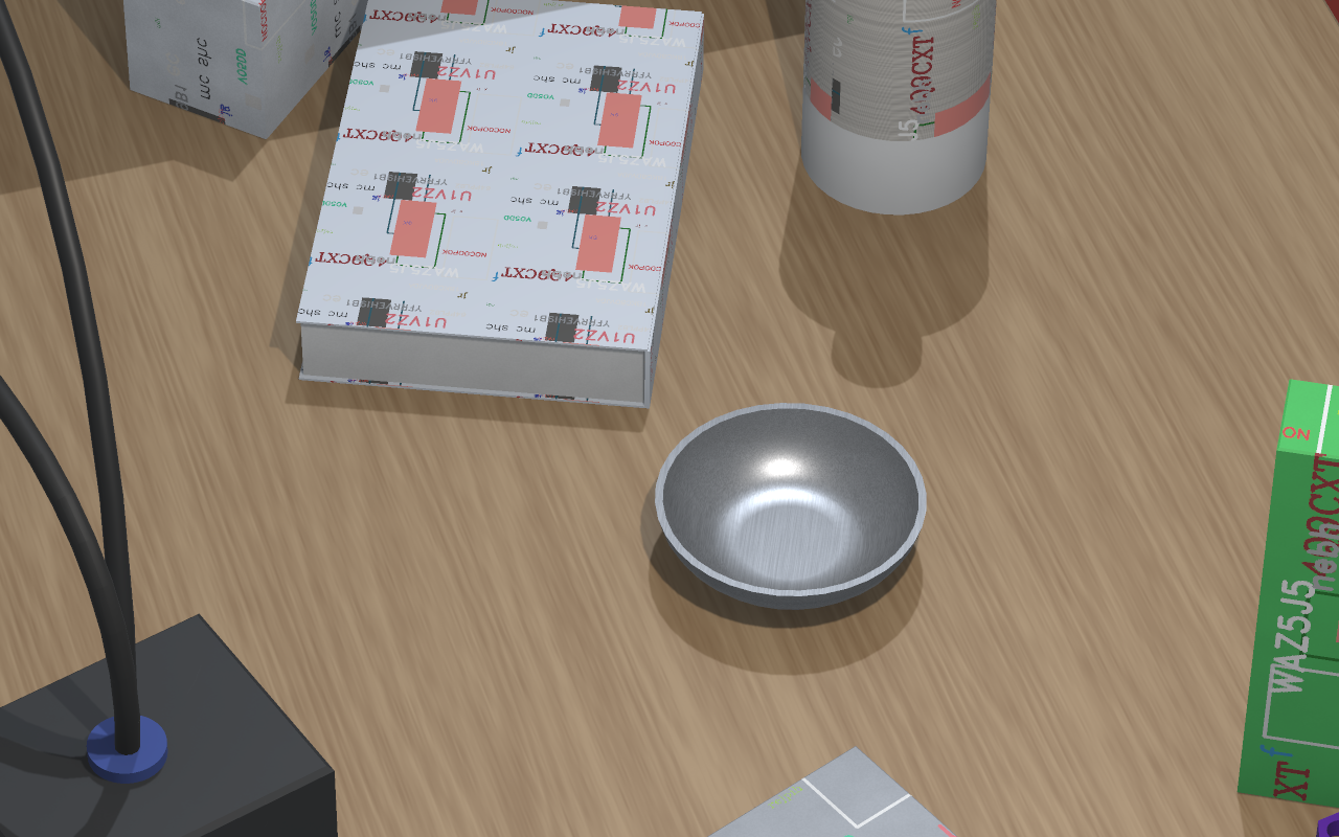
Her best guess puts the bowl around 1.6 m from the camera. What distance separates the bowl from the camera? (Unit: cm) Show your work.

True size: about 10.2 cm
Endpoints: (656, 506), (926, 506)
Size in the image = 926 - 656 = 270 px
Focal length: about 5780 px
Depth = focal length * true size / size in the image = 5780 * 10.2 / 270 = 218.4 cm
